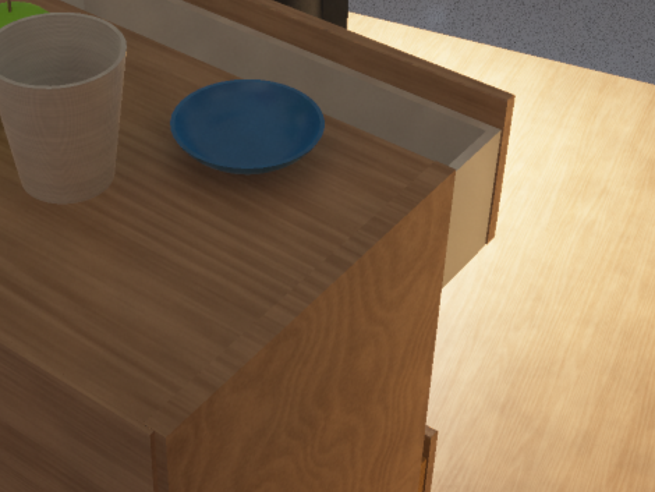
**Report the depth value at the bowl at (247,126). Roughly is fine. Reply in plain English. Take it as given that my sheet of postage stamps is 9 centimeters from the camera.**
The range from the camera to the bowl at (247,126) is 92 centimeters.

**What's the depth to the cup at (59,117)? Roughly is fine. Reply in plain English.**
The cup at (59,117) is at a depth of 80 centimeters.

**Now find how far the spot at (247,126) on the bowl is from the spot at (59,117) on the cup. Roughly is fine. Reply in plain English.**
In the real scene, the spot at (59,117) on the cup and the spot at (247,126) on the bowl are separated by 16 centimeters, point to point.

